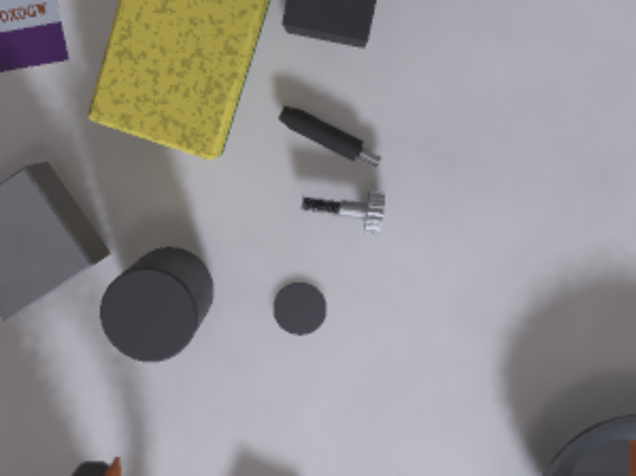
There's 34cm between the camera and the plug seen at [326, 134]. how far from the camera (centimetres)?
34cm
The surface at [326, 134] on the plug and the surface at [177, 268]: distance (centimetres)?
approximately 8.8cm
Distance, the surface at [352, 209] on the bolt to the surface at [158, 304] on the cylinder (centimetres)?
approximately 9.4cm
